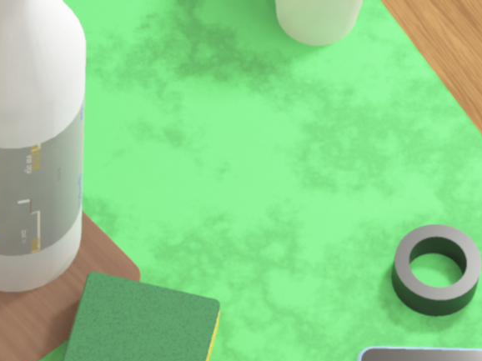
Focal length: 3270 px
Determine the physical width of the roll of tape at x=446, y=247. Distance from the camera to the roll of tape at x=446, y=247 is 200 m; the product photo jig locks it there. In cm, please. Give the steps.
200 m can't be right, so I'll go by the picture.
Distance from the camera ~ 178.8 cm
Edges: (393, 259), (478, 280)
Apparent size = sqrt((478 - 393)**2 + (280 - 259)**2) = 88 px
Actual size = distance from the camera * apparent size / focal length = 178.8 * 88 / 3270 = 4.8 cm
